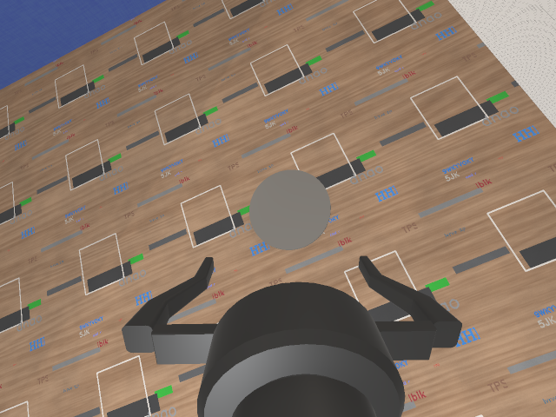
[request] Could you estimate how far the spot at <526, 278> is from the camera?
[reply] 28.9 centimeters.
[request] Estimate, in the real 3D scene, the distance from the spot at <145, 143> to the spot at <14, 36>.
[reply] 37 centimeters.
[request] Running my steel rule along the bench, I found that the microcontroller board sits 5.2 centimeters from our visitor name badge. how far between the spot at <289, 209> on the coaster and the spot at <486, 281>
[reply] 22.1 centimeters.
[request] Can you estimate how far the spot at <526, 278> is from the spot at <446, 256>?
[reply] 7.5 centimeters.
